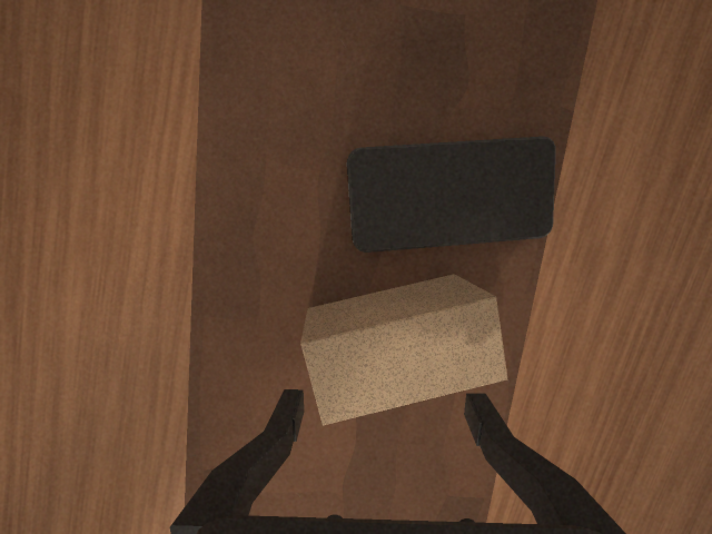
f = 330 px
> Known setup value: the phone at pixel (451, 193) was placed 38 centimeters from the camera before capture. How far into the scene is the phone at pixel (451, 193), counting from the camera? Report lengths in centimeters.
38 centimeters
